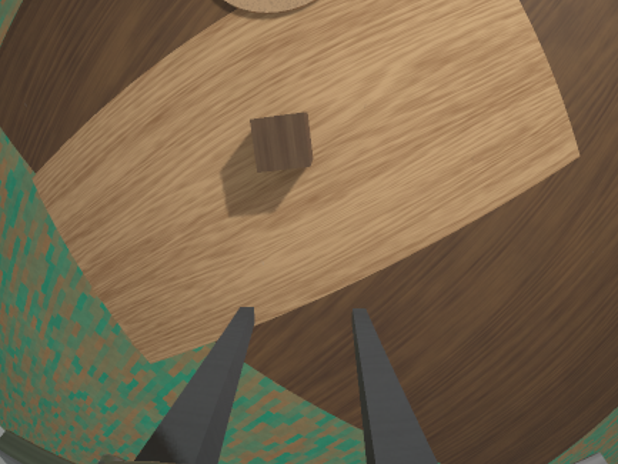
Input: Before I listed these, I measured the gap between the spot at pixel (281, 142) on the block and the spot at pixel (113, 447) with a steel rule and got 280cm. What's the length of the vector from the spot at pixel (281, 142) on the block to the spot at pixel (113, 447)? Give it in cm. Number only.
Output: 280
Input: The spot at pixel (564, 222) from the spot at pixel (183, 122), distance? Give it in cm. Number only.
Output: 30.2
